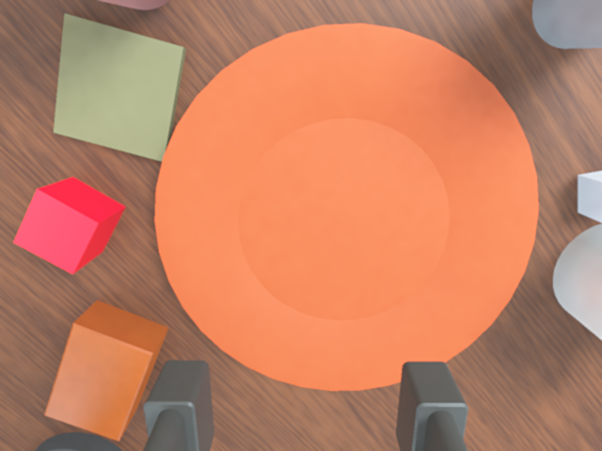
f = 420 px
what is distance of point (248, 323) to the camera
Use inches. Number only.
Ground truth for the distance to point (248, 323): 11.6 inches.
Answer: 11.6
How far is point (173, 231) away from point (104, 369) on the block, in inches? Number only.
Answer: 4.1
